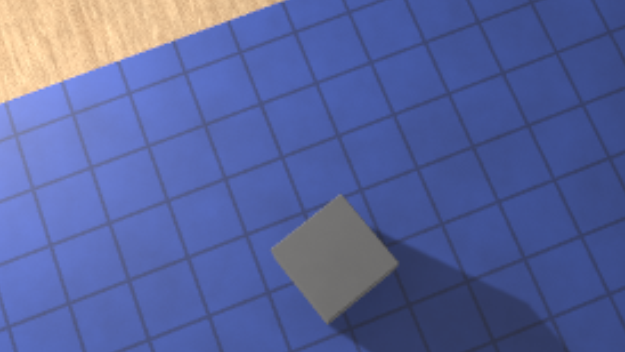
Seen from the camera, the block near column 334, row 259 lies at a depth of 40.3 cm.
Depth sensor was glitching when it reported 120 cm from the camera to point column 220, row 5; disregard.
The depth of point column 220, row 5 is 123 cm.
